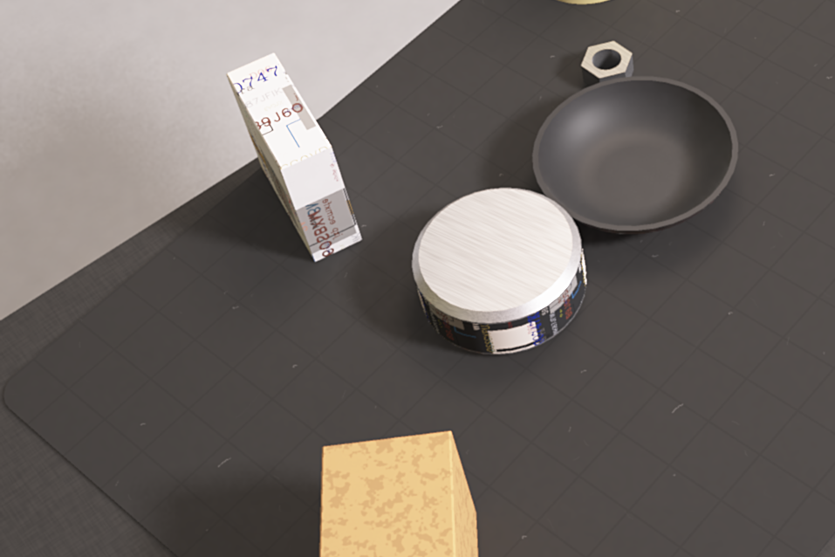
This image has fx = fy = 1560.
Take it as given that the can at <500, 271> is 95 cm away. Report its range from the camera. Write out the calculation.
Depth = 95.0 cm (given)
No estimate is needed, so the answer is 95.0 cm.
